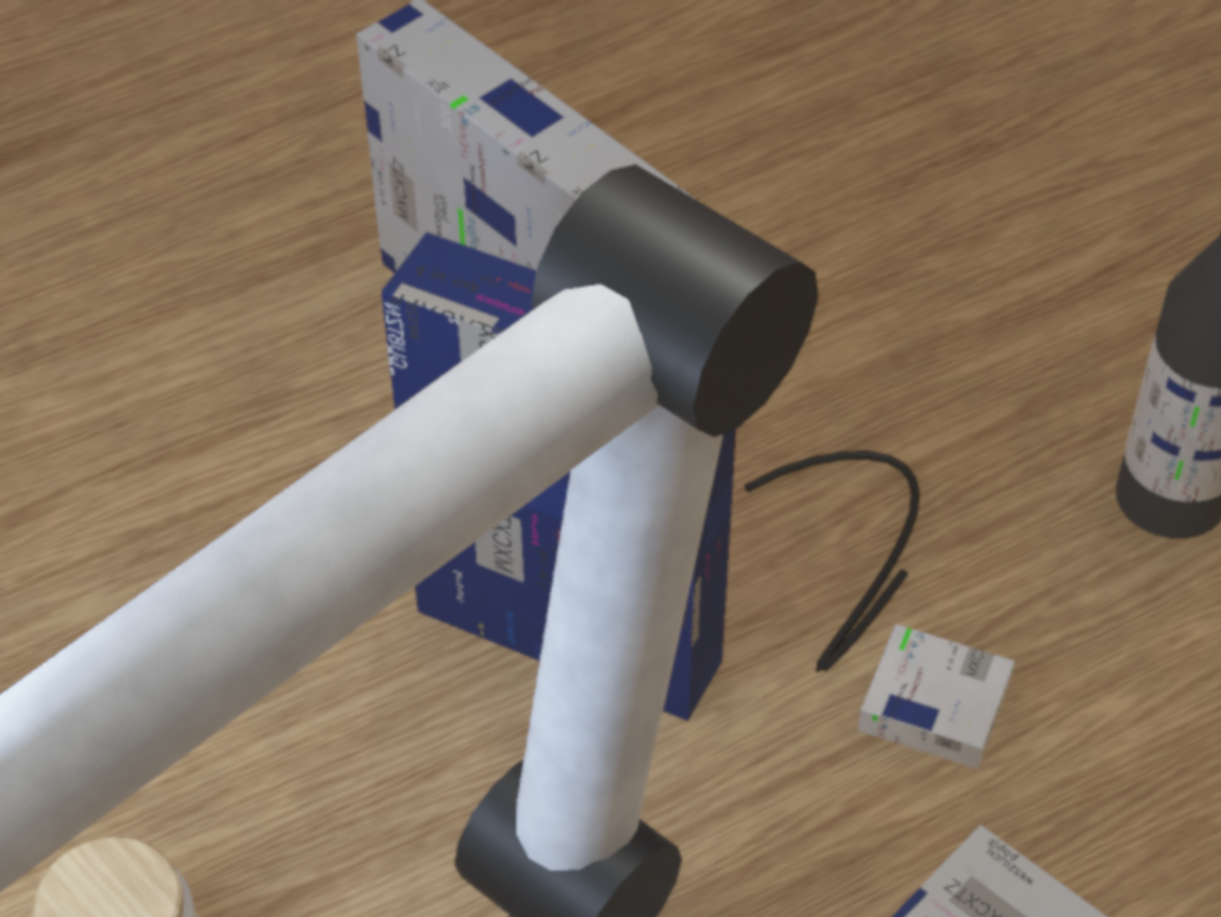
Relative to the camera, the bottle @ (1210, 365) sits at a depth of 146 cm.
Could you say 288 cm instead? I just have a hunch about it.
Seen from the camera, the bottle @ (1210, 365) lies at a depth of 146 cm.
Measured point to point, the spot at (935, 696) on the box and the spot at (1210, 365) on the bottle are 26 cm apart.
